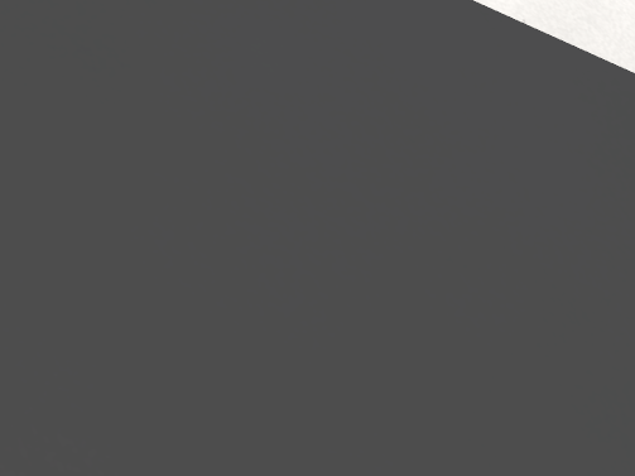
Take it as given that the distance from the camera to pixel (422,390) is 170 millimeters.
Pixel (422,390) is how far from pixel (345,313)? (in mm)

8 millimeters.

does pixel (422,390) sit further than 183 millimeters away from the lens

No.

